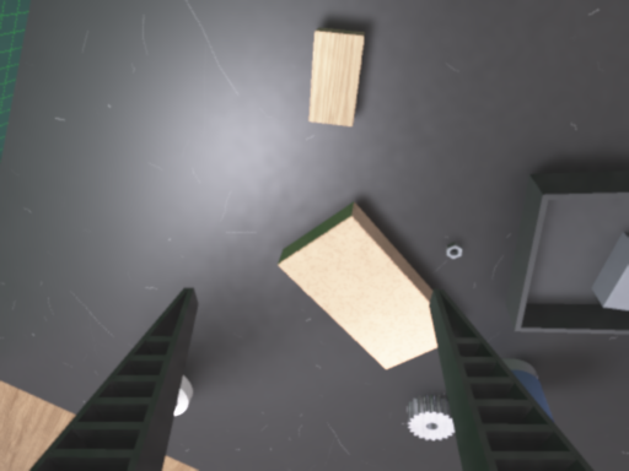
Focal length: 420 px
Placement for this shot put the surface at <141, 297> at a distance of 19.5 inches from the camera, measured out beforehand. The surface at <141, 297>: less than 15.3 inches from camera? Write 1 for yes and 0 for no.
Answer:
0
